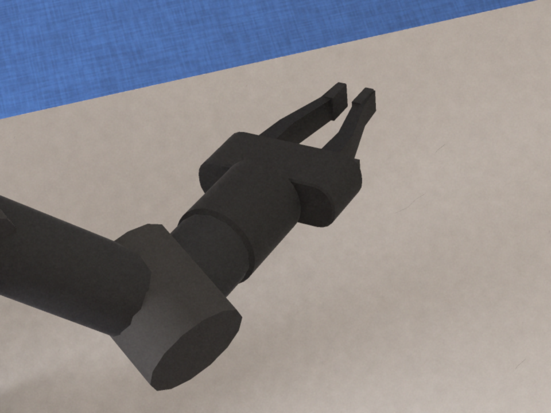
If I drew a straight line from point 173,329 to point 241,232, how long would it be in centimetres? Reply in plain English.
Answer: That's roughly 10.6 cm.
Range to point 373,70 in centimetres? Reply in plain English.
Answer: It's 138.4 cm away.
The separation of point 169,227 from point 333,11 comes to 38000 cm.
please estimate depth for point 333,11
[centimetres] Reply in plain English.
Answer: Its depth is about 243.8 cm.
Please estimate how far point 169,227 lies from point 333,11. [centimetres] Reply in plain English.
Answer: Roughly 119.8 cm. The 38000 cm figure must have the wrong number or unit.
